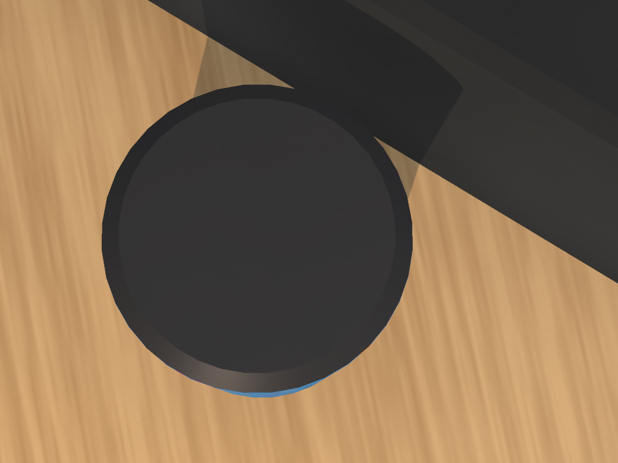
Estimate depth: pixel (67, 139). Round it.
about 41 cm
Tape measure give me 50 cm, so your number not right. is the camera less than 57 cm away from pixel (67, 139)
yes
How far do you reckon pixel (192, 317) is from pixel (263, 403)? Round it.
about 15 cm
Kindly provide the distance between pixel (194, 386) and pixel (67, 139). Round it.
about 10 cm
